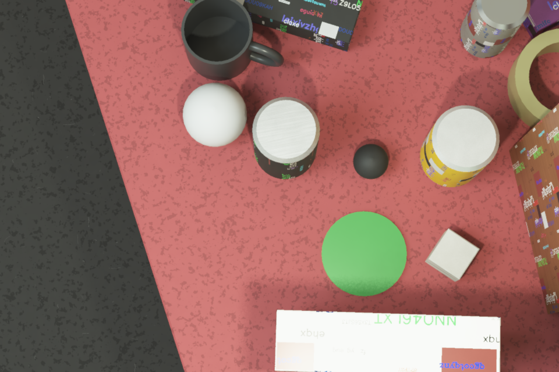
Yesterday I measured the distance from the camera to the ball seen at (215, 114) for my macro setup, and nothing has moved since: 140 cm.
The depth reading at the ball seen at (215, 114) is 140 cm.
